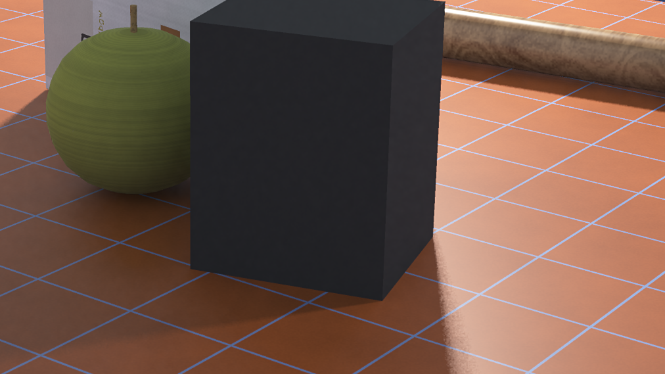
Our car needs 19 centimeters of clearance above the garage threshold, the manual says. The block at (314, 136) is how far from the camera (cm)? 54.7 centimeters.
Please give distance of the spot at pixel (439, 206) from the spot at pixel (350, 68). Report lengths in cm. 12.1 centimeters.
